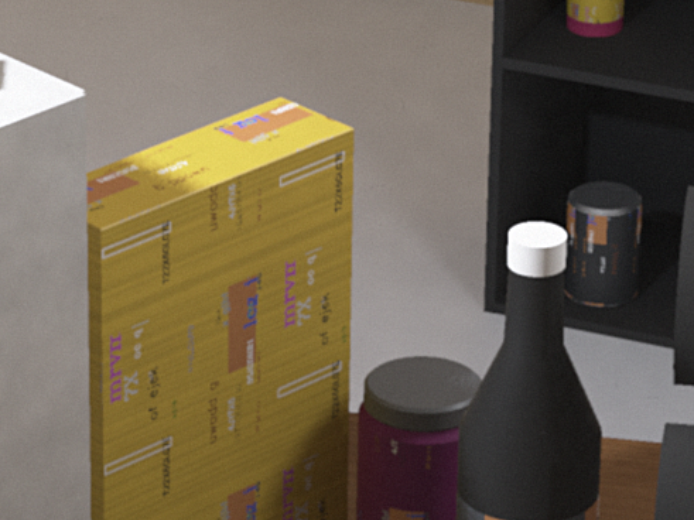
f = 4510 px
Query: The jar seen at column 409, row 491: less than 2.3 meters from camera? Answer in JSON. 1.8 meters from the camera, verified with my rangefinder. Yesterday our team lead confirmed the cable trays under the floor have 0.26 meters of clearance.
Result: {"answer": true}
